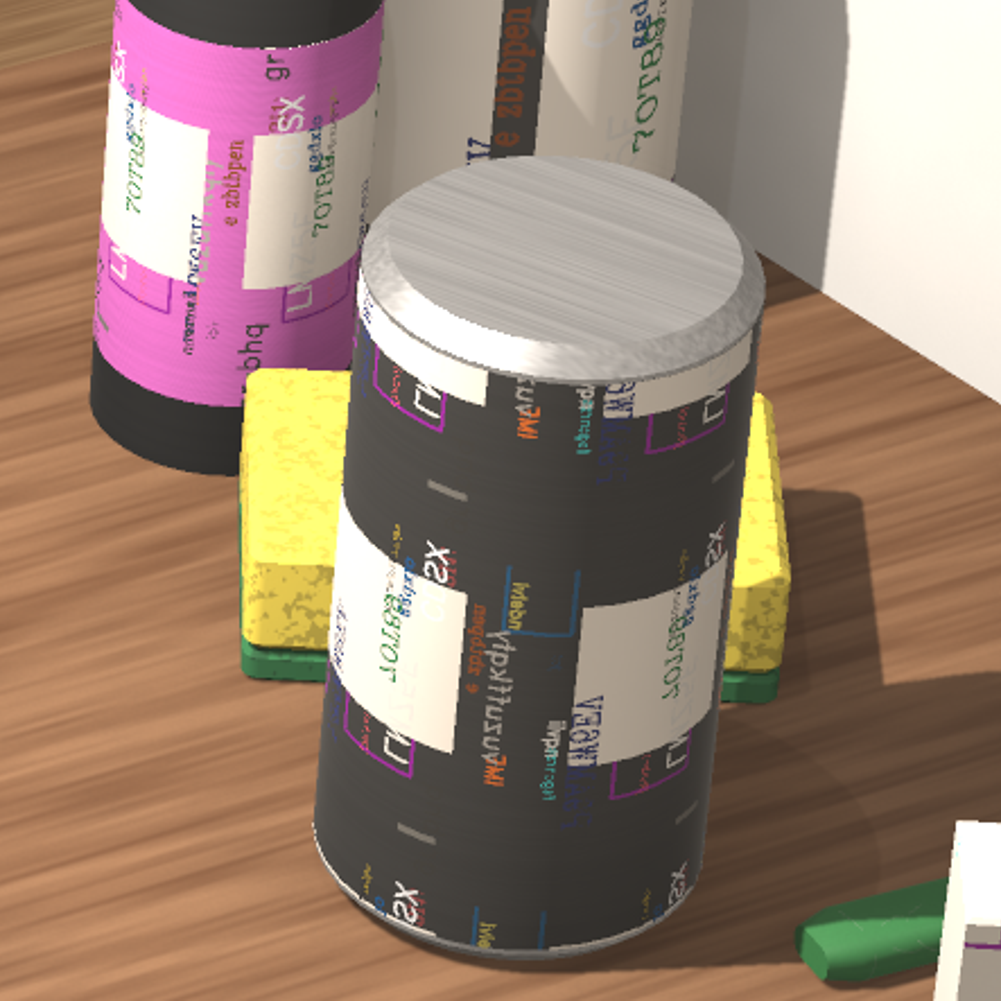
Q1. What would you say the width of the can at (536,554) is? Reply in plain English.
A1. Something like 7 cm.

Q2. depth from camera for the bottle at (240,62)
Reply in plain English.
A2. Approximately 162 cm.

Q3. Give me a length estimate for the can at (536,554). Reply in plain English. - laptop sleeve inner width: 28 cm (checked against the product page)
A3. It's about 13 cm long.

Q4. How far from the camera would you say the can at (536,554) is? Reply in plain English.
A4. The depth is 150 cm.

